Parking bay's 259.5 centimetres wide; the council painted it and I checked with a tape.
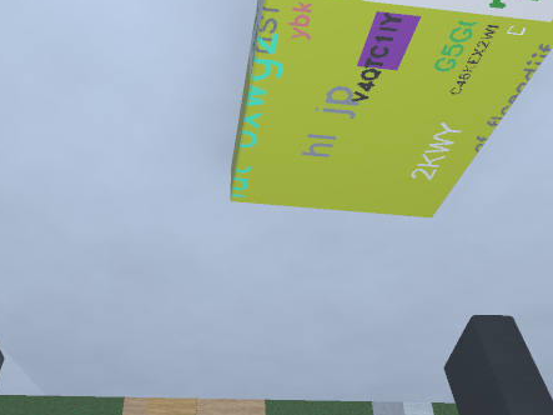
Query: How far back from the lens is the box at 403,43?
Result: The box at 403,43 sits about 16.5 centimetres away.
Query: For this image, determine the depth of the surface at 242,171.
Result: Estimated at 21.1 centimetres.
